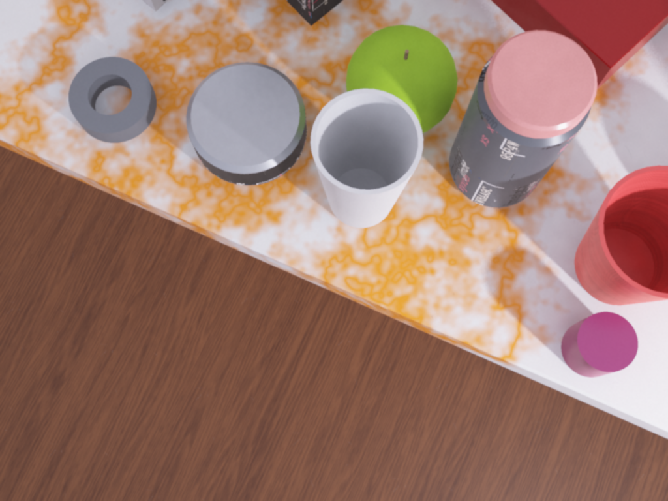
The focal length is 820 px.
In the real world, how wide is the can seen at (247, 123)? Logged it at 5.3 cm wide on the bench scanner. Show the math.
True span = 5.3 cm, as given
Answer: 5.3 cm
